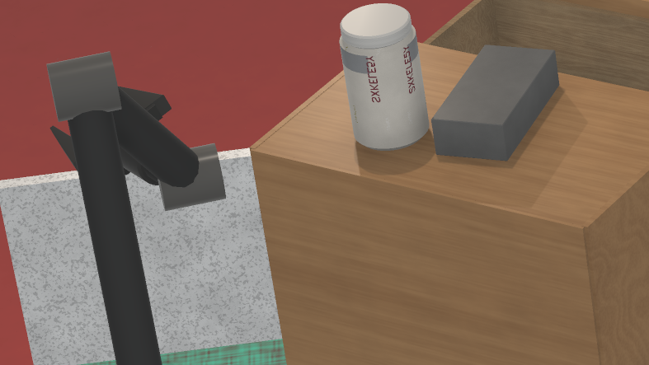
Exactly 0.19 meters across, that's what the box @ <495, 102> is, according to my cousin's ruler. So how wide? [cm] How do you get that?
Real size ~ 19.0 cm (your figure)
No estimate is needed, so the answer is 19.0 cm.
